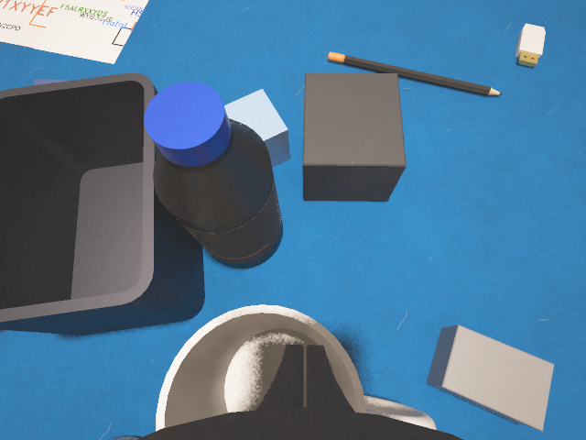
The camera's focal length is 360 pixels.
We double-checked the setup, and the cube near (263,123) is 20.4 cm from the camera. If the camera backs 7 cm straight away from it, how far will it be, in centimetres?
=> 27.4 cm
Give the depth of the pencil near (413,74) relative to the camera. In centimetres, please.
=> 24.7 cm
